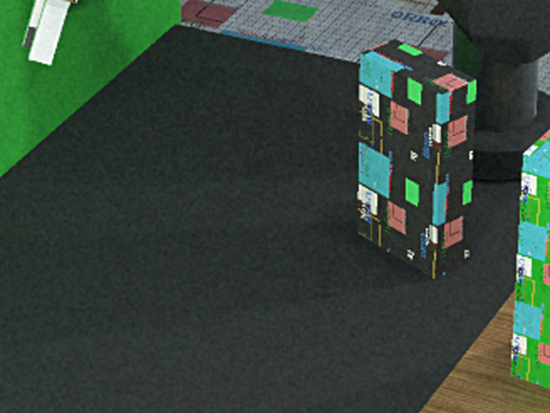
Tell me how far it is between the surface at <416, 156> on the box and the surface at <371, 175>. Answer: Approximately 6cm.
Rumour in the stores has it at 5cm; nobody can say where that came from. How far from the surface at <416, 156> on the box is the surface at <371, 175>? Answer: Approximately 6cm.
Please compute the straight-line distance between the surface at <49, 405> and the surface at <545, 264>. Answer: Approximately 37cm.
